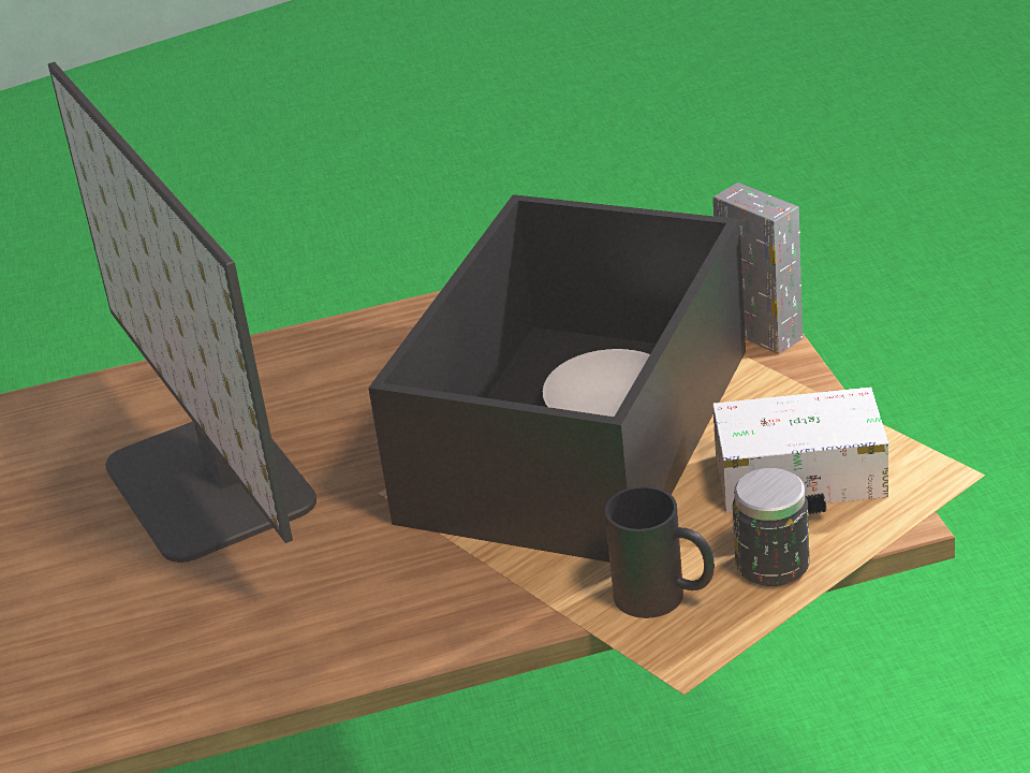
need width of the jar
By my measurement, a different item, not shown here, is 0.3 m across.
around 0.07 m
